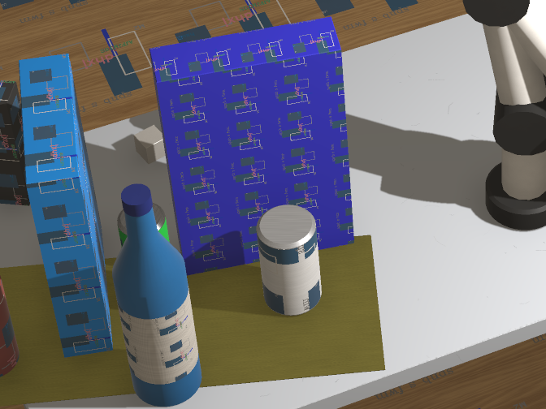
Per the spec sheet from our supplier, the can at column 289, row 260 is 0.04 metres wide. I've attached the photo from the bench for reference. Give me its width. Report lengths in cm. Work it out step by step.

Actual span = 4.0 cm (your figure)
There's nothing to calculate: the width is 4.0 cm.
